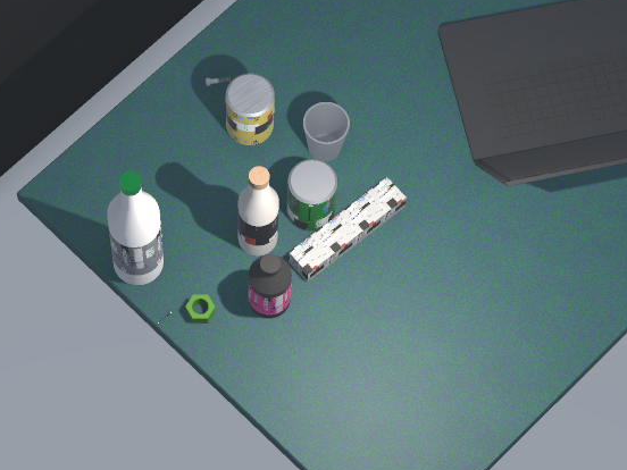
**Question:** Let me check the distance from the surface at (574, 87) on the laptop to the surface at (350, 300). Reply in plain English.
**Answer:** Around 0.5 m.

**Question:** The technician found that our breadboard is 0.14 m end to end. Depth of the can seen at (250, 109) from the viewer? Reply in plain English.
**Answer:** The depth is 3.52 m.

